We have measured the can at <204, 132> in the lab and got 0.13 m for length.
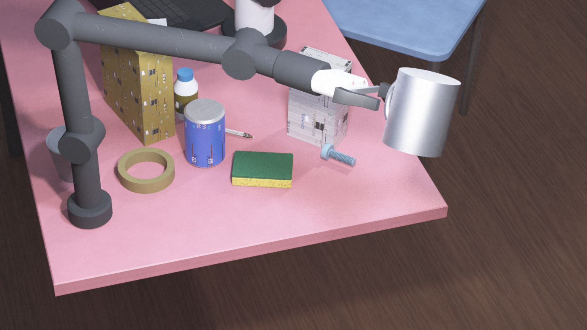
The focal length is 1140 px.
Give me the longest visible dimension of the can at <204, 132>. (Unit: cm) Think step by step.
True size ~ 13.0 cm (from the question)
Answer: 13.0 cm
